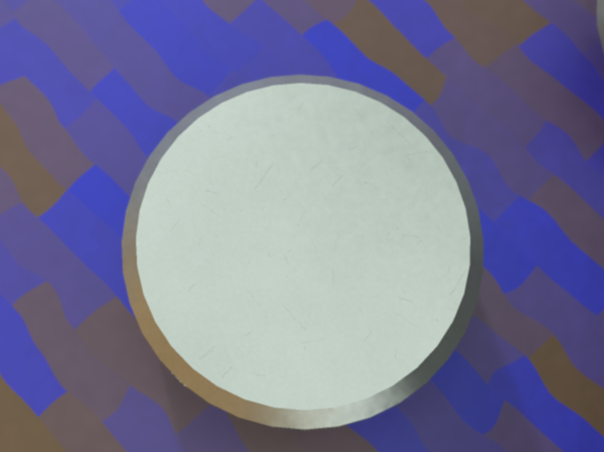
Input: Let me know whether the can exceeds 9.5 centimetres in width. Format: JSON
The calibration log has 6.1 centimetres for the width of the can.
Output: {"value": false}
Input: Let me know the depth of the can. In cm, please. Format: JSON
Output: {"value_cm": 14}
